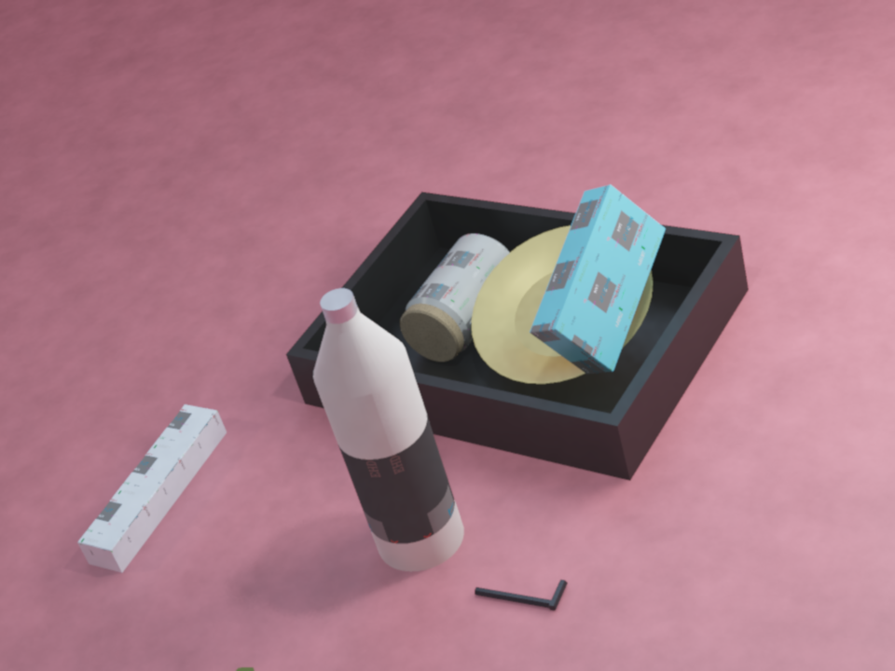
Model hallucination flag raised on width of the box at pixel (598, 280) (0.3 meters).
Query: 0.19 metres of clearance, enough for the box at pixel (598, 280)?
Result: yes
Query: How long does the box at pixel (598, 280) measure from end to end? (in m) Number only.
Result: 0.18
